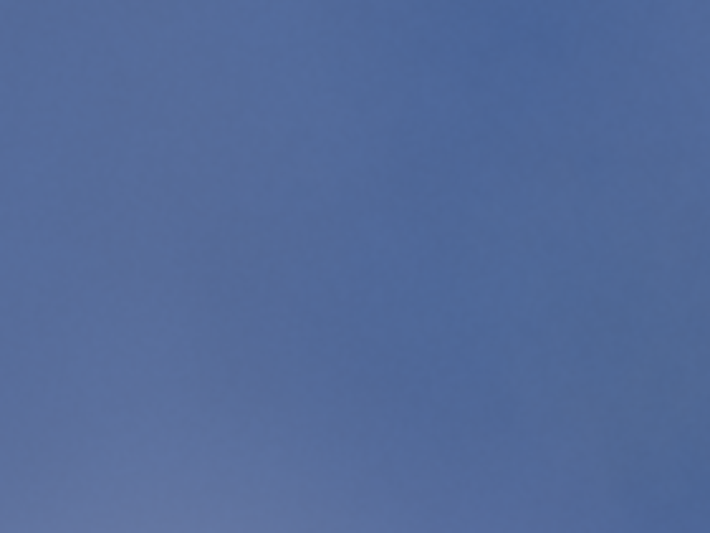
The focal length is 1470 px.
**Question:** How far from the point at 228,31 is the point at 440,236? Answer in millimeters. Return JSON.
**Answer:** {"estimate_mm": 27}

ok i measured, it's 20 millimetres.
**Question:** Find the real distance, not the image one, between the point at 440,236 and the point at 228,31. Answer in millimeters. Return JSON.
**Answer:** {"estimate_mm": 20}

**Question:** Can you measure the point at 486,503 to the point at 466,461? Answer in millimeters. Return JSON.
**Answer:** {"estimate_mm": 3}

